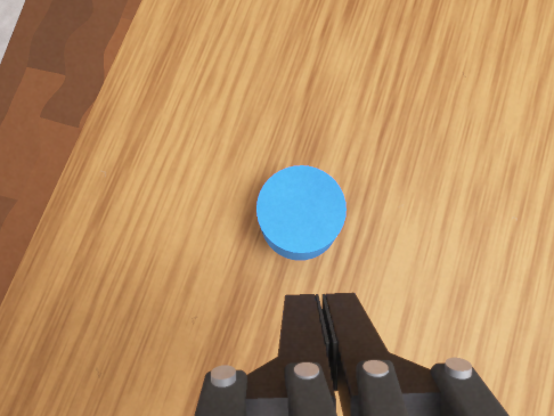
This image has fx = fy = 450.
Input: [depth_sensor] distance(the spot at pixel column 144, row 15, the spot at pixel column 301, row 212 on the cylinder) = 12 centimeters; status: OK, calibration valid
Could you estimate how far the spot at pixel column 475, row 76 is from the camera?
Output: 19.3 centimeters
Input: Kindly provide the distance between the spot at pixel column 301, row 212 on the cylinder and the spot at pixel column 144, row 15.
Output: 12 centimeters
